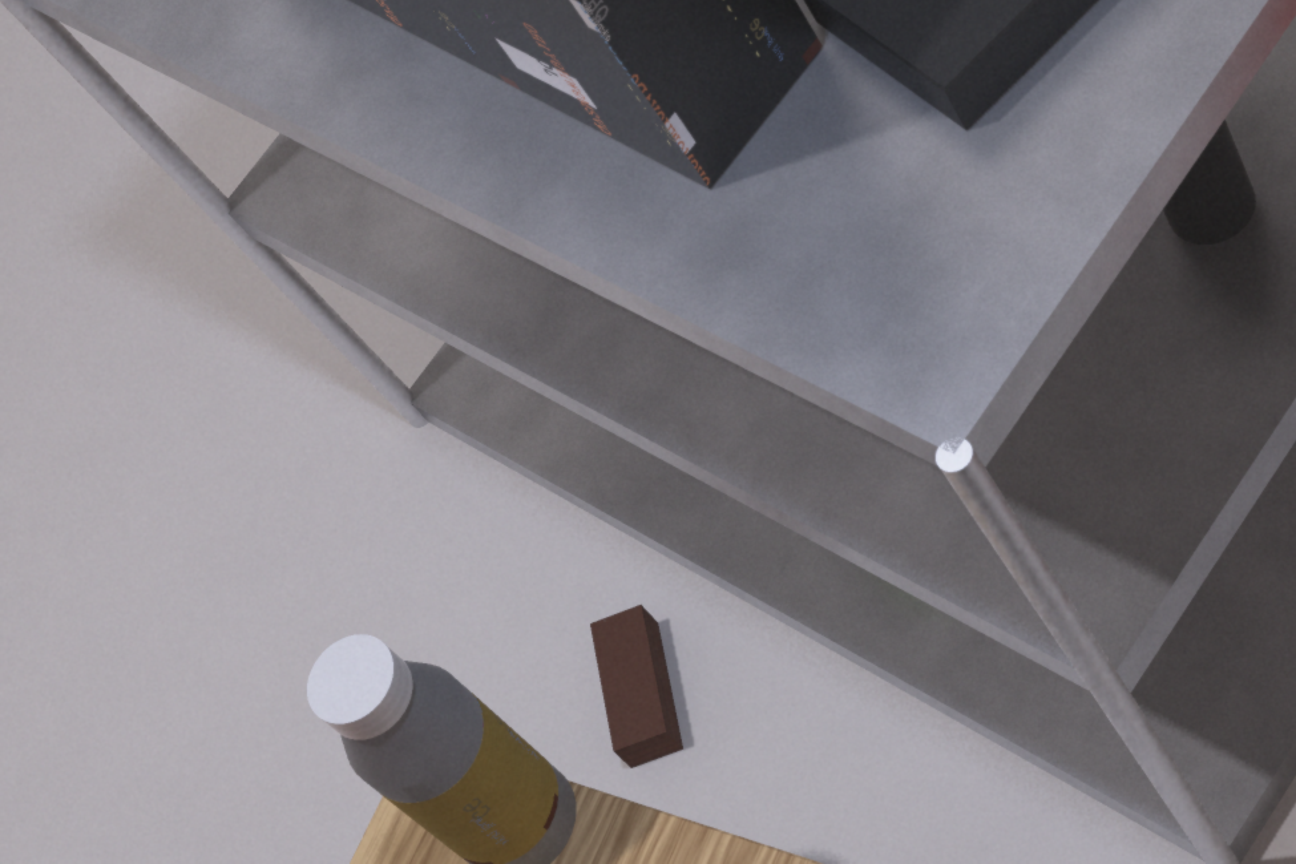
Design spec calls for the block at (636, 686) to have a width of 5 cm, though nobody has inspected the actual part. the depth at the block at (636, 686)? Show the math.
Actual size ≈ 2.7 cm
Opposite edges: (603, 693), (669, 679)
Apparent size = √((669 − 603)² + (693 − 679)²) = 67 px
Focal length ≈ 2860 px
Distance from the camera = focal length × actual size ÷ apparent size = 2860 × 2.7 ÷ 67 = 115.3 cm
